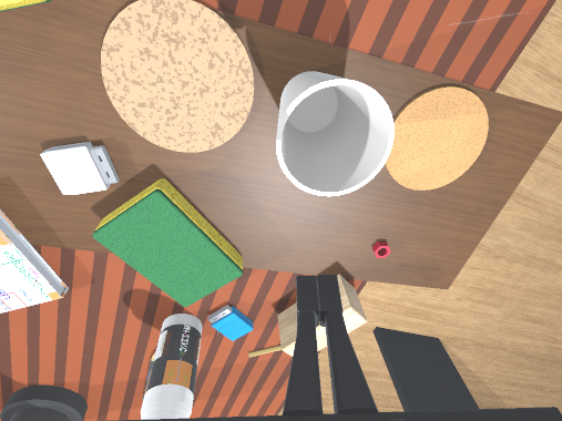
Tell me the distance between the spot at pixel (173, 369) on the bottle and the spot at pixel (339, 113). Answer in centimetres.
28cm
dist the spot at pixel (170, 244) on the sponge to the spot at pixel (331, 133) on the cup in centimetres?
17cm
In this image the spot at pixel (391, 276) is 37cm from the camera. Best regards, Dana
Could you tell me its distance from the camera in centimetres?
37cm
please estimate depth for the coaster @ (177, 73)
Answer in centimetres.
24cm
